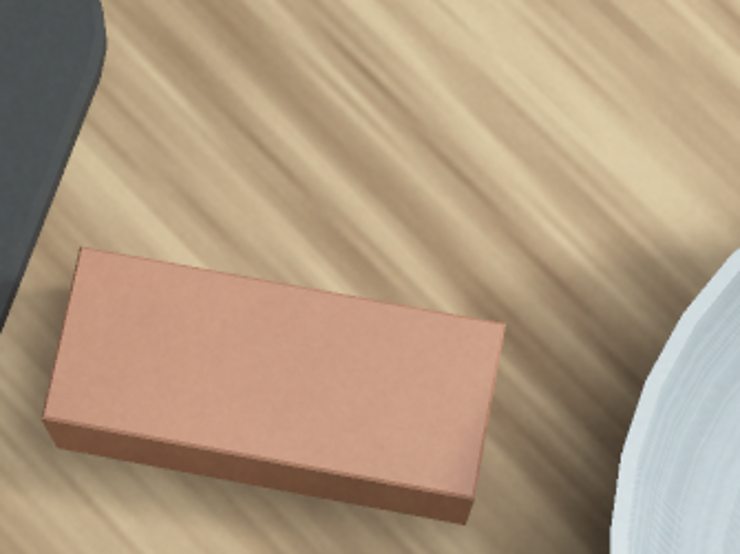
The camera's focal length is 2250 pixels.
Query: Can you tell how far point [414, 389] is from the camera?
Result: 45 centimeters
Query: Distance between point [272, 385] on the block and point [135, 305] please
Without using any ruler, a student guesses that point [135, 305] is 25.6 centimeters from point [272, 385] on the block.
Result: 3.2 centimeters
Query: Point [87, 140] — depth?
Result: 49.5 centimeters
